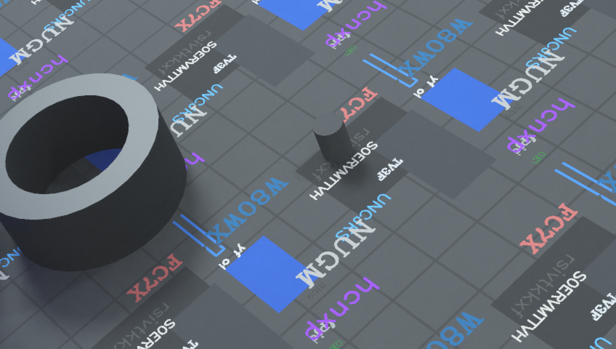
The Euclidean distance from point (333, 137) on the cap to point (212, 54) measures 14.4 centimetres.
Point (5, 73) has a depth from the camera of 90 centimetres.
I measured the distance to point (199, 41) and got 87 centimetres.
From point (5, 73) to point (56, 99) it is 12.5 centimetres.
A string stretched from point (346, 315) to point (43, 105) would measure 23.5 centimetres.
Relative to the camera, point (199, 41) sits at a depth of 87 centimetres.
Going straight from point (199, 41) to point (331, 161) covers 15.7 centimetres.
